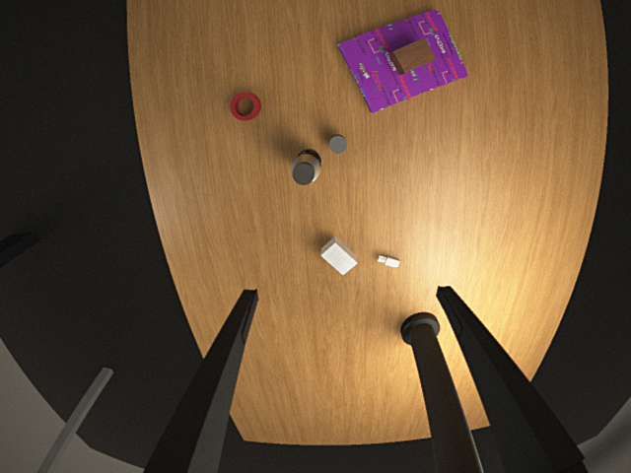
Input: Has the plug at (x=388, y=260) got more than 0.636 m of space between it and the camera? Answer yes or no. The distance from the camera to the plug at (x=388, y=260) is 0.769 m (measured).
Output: yes
